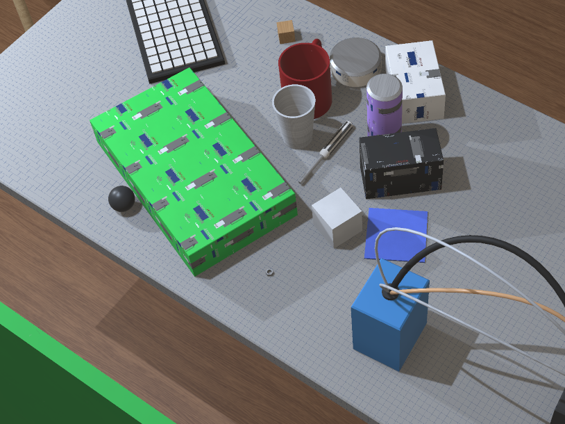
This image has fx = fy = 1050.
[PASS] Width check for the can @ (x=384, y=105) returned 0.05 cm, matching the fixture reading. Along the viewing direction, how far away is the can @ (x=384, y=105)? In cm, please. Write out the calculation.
0.05 cm can't be right, so I'll go by the picture.
True size ≈ 5.1 cm
Edge pixels: (367, 104), (402, 104)
Apparent size = 402 − 367 = 35 px
Depth = focal length × true size / apparent size = 1050 × 5.1 / 35 = 153.0 cm
